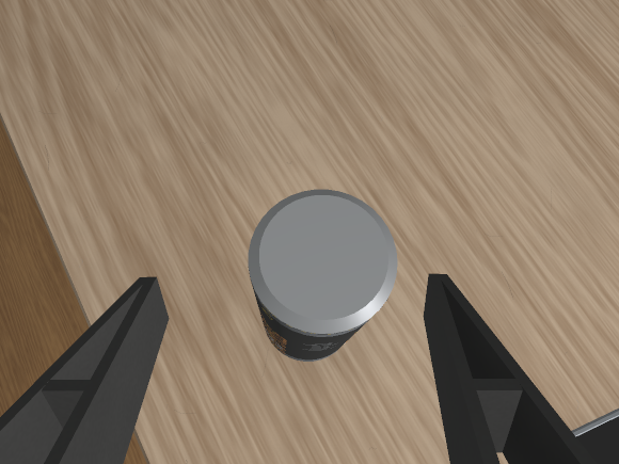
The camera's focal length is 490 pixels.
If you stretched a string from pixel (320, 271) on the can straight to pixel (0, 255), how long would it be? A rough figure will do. 101 cm
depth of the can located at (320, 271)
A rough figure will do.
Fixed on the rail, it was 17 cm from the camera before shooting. 17 cm
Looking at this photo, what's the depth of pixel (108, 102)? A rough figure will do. 34 cm
